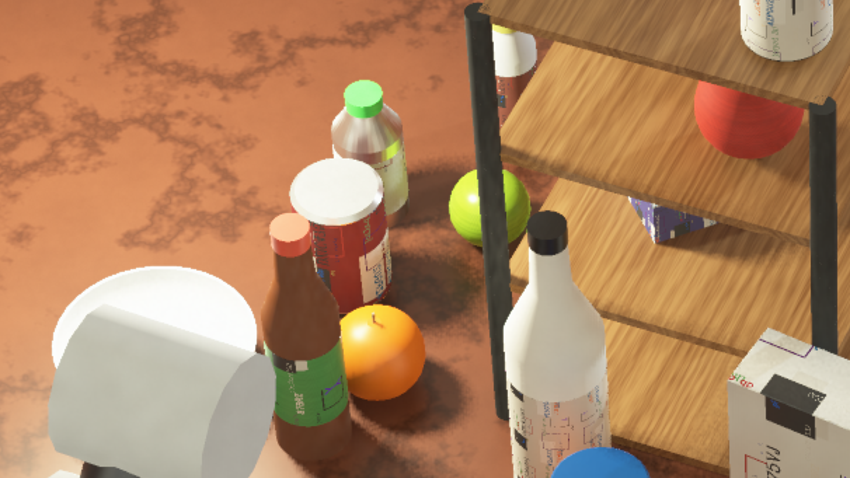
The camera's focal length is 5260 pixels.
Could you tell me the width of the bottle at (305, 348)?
0.06 metres
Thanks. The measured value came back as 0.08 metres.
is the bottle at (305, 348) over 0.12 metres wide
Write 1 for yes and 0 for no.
0
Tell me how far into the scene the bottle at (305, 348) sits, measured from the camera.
5.45 metres
